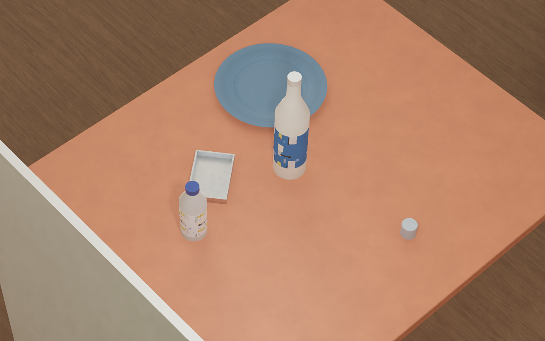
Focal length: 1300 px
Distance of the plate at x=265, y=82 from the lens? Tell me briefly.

Close to 3.11 metres.

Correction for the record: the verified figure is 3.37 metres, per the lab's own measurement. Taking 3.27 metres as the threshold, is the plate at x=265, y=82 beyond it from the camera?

Yes.

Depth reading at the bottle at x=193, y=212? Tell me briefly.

2.97 metres.

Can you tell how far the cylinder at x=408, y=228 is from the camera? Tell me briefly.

The depth is 3.05 metres.

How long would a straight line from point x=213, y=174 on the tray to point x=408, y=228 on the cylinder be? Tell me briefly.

0.5 metres

